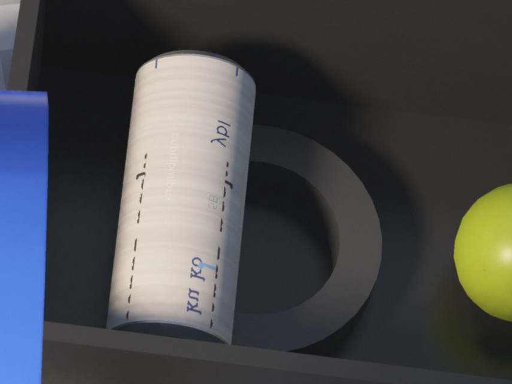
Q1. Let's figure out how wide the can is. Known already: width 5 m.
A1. That 5 m doesn't fit this picture. I'd estimate 5 cm.

